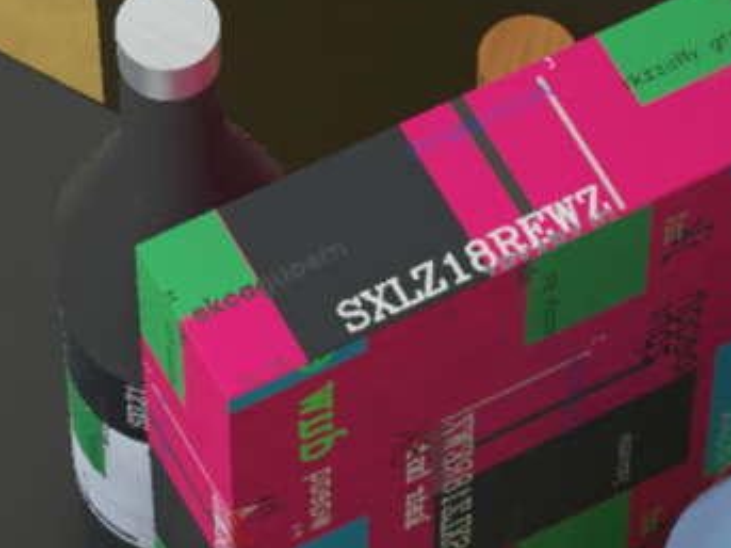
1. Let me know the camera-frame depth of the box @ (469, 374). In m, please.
1.79 m.
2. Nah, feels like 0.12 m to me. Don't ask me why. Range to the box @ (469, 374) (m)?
1.79 m.
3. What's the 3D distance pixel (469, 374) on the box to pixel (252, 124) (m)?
0.96 m.
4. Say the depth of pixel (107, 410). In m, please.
1.92 m.
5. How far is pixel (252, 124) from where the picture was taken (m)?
2.75 m.
